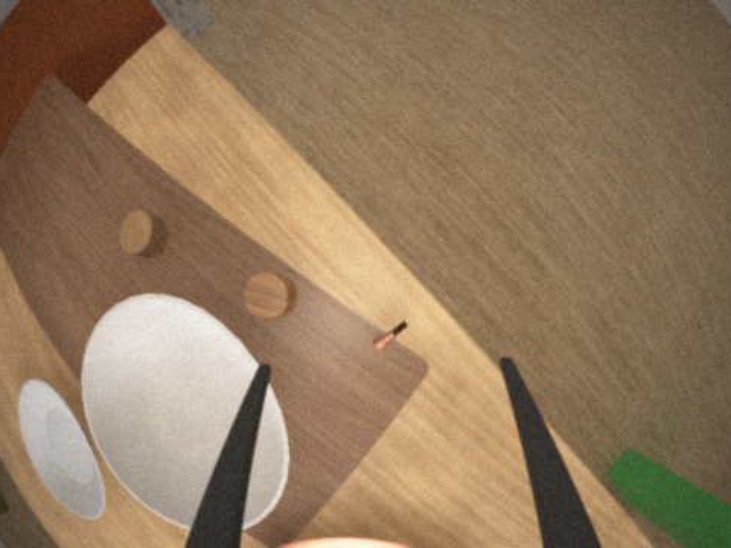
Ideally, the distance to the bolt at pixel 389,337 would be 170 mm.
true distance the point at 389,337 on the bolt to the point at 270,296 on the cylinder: 77 mm.
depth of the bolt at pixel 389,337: 204 mm.
